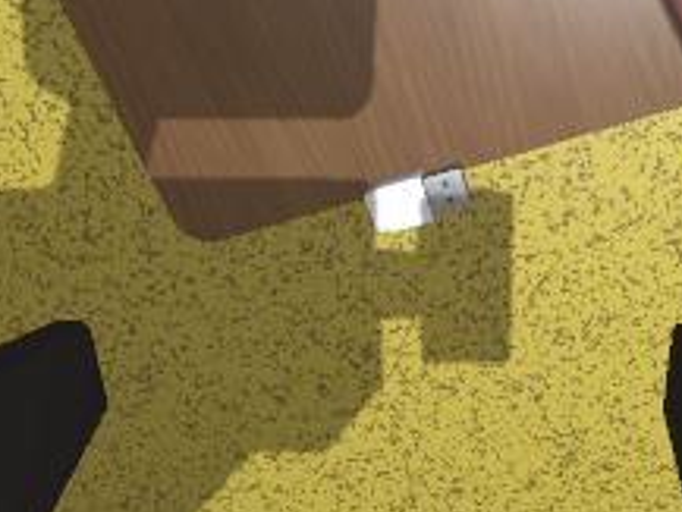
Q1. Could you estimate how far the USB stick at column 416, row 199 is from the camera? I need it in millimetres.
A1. 225 mm

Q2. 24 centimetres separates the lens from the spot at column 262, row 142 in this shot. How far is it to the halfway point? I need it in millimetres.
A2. 120 mm

